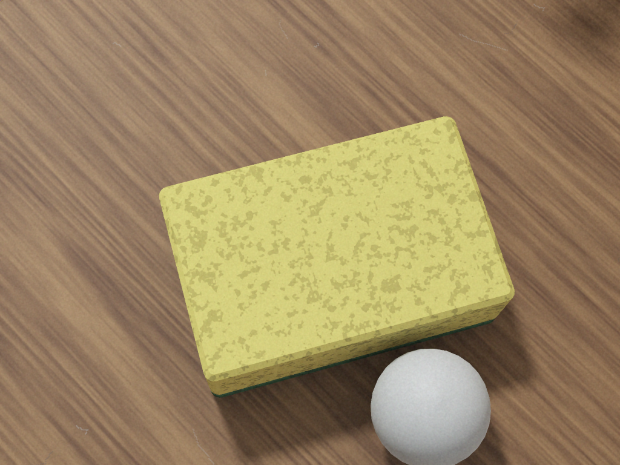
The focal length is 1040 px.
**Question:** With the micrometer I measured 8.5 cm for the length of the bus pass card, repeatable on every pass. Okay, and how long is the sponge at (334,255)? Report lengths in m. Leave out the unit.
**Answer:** 0.113

